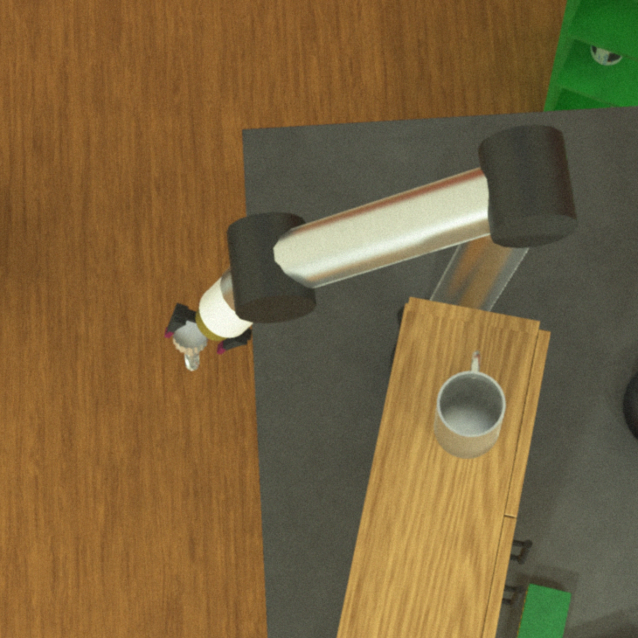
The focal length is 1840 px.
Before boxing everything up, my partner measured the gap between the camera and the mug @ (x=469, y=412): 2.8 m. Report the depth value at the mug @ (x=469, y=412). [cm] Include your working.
Depth = 280.0 cm (as stated)
Answer: 280.0 cm
